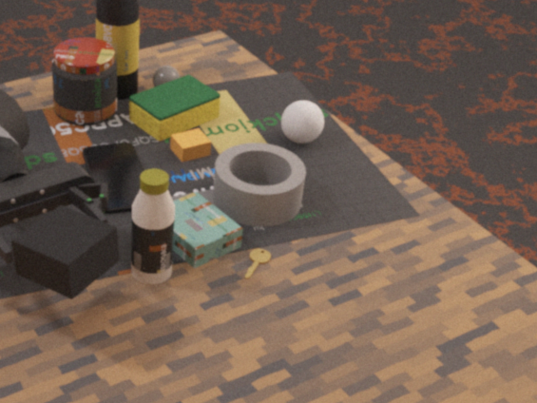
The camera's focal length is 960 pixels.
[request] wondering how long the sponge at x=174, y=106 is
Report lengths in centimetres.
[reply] 12.1 cm
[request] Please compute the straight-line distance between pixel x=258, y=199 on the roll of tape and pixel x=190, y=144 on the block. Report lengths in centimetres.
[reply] 16.3 cm
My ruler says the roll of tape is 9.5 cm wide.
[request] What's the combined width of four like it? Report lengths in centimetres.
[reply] 38 cm
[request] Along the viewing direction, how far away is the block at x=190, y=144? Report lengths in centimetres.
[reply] 113.5 cm
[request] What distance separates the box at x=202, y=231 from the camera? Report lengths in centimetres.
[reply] 99.4 cm
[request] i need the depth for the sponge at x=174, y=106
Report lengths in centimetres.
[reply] 117.2 cm
